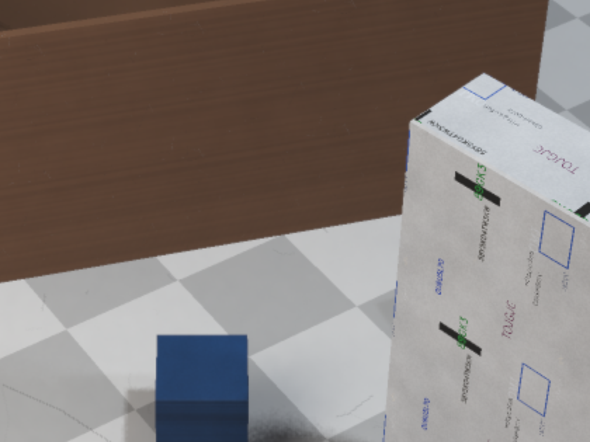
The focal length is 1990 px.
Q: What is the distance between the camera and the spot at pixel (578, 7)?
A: approx. 95.7 cm
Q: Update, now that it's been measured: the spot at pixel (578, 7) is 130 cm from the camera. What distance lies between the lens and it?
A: 130 cm
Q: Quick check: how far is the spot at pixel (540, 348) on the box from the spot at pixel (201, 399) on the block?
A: approx. 20.6 cm
